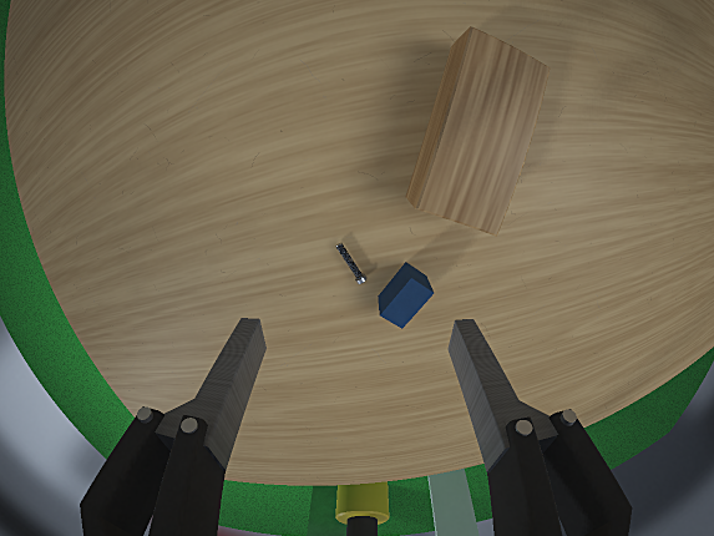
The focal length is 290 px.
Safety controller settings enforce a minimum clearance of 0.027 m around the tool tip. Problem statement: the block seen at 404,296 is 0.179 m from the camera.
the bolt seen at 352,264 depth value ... 0.193 m.
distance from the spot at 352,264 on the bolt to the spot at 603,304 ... 0.243 m.
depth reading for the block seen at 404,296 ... 0.179 m.
